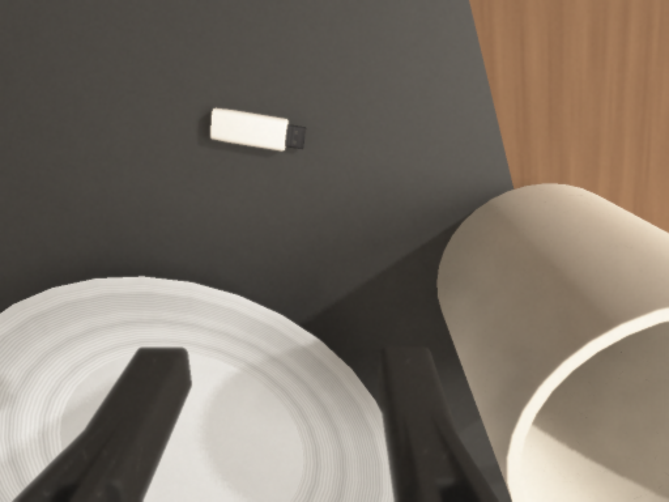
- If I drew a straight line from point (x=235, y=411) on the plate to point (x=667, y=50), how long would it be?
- 224mm
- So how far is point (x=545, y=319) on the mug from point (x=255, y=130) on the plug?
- 116mm
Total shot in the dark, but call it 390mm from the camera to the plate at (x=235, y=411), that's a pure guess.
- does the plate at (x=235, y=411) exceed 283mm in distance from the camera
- no
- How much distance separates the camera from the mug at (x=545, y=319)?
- 116mm
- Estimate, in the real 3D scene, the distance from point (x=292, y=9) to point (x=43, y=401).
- 202mm
